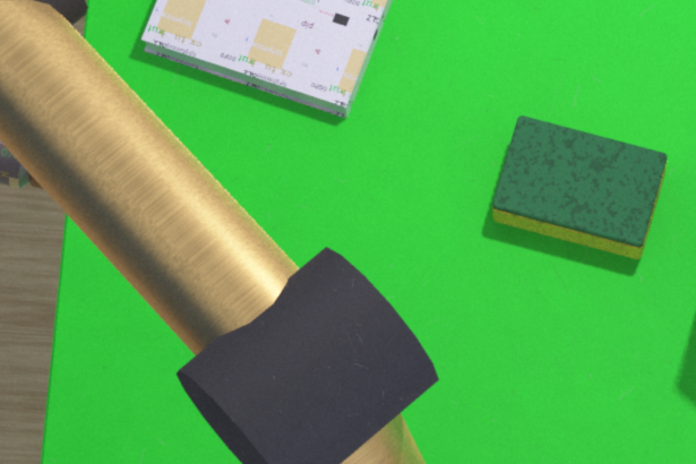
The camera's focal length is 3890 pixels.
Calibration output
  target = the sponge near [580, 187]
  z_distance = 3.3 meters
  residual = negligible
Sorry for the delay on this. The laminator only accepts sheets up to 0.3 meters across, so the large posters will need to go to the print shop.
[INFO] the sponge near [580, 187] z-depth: 3.3 meters
